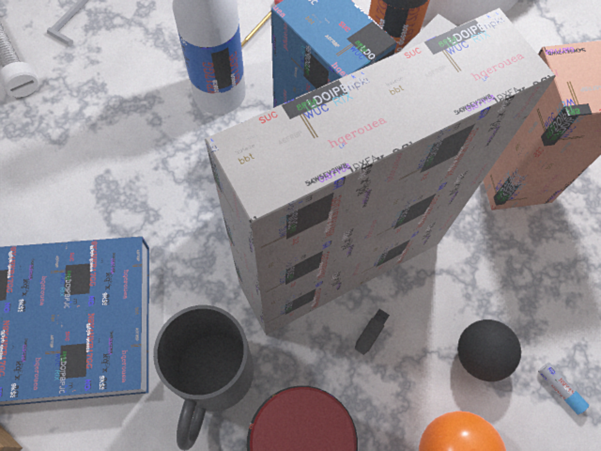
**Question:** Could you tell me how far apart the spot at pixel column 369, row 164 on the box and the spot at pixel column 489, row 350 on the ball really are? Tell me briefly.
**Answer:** Just about 27.5 centimetres.

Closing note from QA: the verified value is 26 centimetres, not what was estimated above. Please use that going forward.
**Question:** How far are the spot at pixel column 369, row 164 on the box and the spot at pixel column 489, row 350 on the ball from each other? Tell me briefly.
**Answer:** 26 centimetres, going by the figure you gave.

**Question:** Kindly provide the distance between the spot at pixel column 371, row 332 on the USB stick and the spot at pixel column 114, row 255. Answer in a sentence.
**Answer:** I get 24.3 centimetres.

